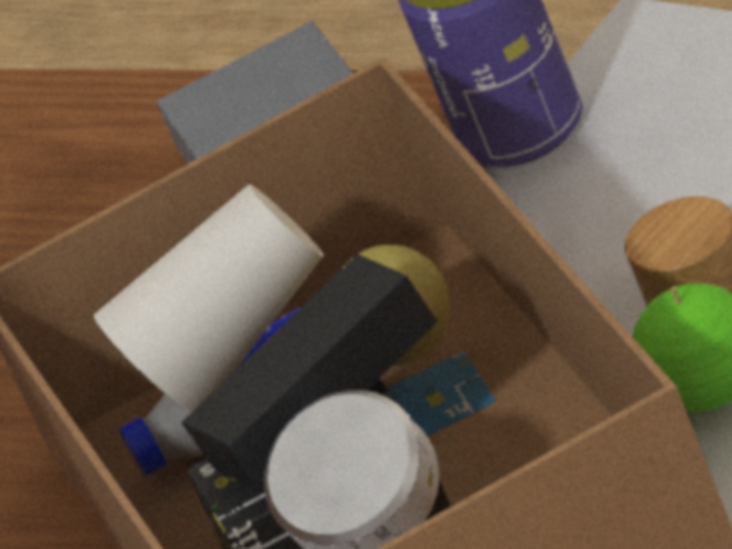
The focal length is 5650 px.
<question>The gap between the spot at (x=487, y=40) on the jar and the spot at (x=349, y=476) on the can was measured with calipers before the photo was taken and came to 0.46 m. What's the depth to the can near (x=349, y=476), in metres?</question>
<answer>3.47 m</answer>
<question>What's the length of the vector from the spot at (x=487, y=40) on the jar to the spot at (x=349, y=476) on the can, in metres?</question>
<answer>0.46 m</answer>
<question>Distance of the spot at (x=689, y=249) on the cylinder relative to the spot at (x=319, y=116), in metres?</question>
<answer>0.28 m</answer>
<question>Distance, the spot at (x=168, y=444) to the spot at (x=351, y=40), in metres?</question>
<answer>1.94 m</answer>
